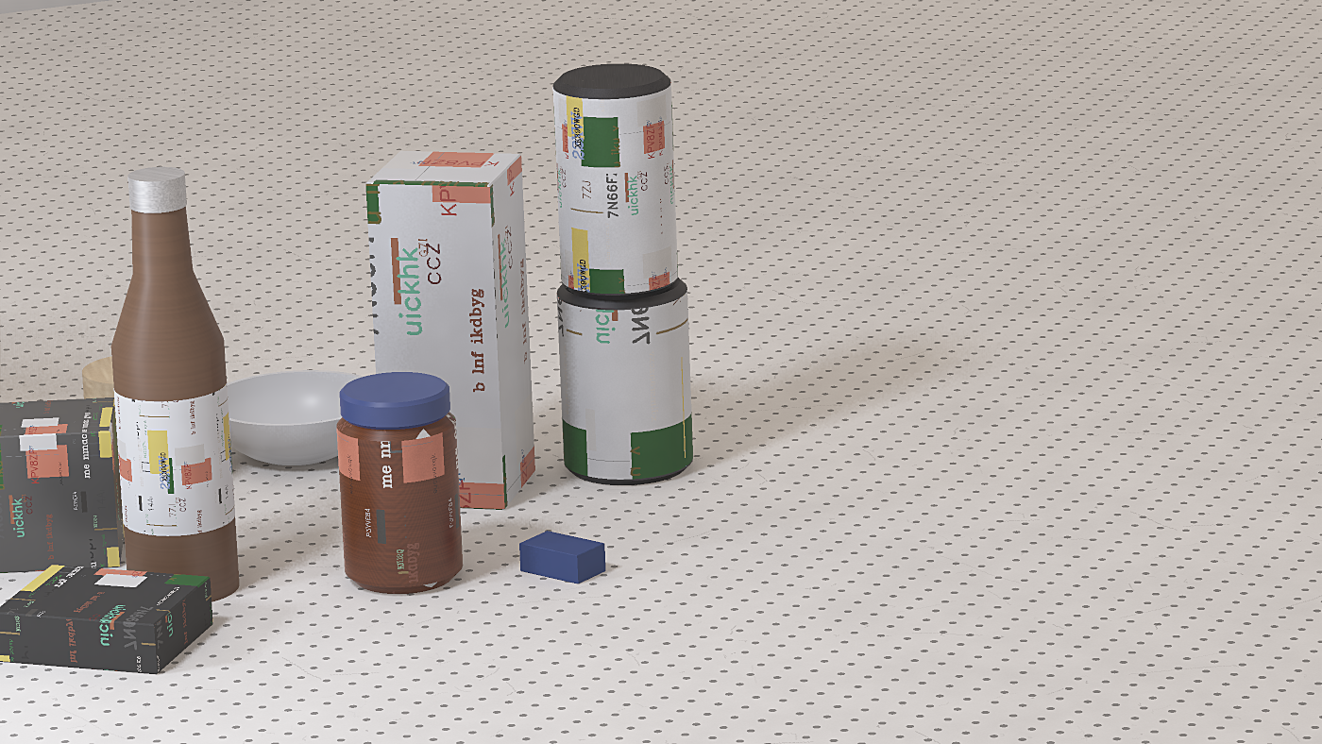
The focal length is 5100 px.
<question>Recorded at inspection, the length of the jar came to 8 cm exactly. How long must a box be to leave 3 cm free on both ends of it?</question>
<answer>14 cm</answer>
